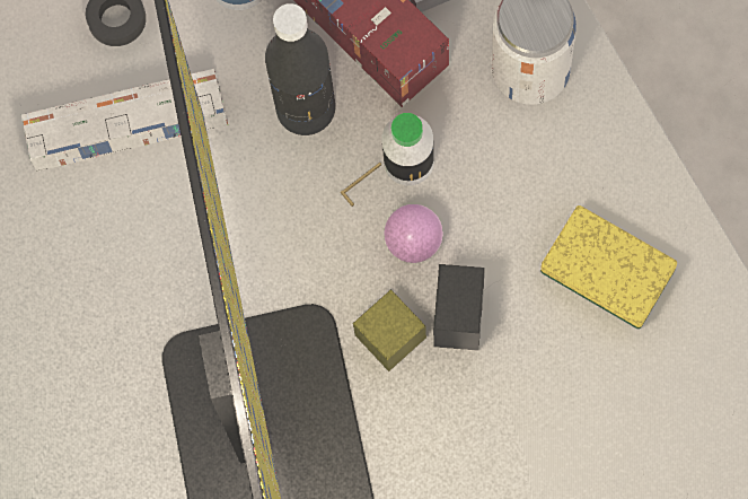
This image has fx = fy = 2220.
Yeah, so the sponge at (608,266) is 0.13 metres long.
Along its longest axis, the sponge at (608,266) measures 0.13 metres.
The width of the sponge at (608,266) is 0.09 metres.
